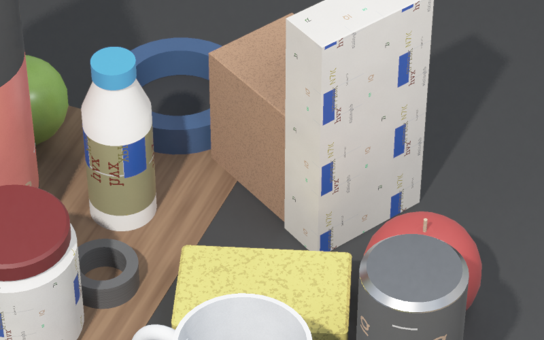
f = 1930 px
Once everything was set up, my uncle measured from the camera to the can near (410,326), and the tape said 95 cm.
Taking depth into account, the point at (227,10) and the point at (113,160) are 22 cm apart.
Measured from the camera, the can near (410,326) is 95 cm away.
